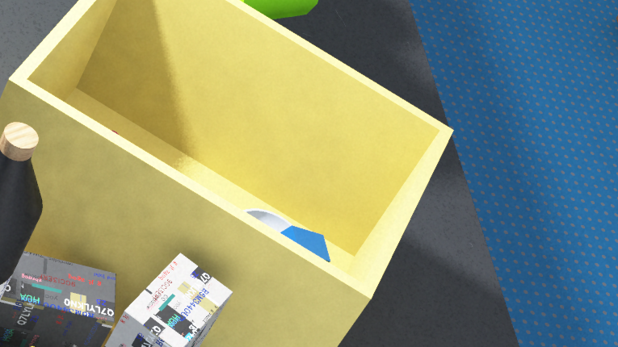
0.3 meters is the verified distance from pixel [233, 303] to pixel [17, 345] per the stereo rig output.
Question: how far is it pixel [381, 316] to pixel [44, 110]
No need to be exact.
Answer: approximately 0.7 meters

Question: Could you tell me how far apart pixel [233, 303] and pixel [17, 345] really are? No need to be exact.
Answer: 0.3 meters

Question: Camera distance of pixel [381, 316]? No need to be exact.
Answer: approximately 2.8 meters

